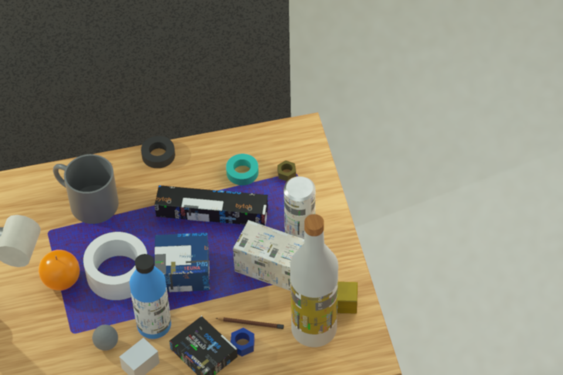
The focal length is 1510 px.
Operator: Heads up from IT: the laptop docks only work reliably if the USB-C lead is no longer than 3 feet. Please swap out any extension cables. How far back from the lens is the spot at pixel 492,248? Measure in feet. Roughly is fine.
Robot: 12 feet
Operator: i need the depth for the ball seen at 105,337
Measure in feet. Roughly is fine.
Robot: 8 feet
